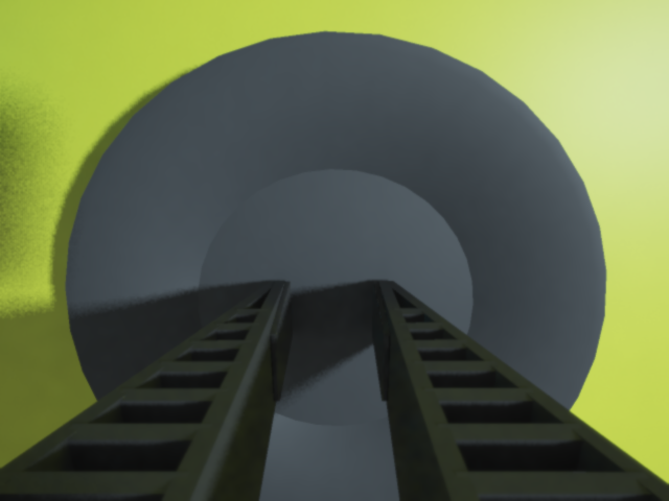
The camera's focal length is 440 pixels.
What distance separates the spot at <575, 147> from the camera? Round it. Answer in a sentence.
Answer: The z-distance from the camera to the spot at <575, 147> is 5 in.
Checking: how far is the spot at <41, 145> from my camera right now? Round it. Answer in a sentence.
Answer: Along the camera's viewing axis, the spot at <41, 145> is 5 in out.
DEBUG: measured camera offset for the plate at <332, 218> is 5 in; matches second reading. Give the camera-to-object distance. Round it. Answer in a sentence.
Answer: The plate at <332, 218> has a depth from the camera of 5 in.
